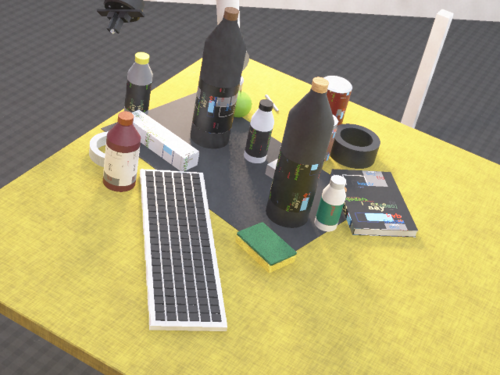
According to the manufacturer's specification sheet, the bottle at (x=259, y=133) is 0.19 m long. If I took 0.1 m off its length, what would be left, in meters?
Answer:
0.09 m
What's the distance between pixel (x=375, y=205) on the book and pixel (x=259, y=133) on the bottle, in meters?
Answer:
about 0.37 m
